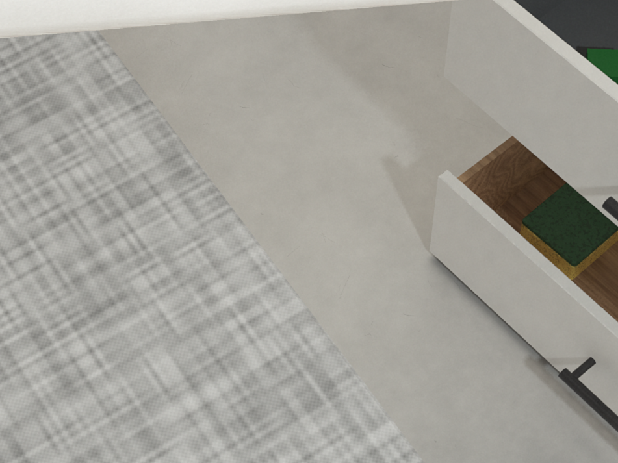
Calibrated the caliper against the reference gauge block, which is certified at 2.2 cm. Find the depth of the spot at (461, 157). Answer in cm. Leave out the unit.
166.7

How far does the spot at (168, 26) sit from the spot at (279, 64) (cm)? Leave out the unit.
13.7

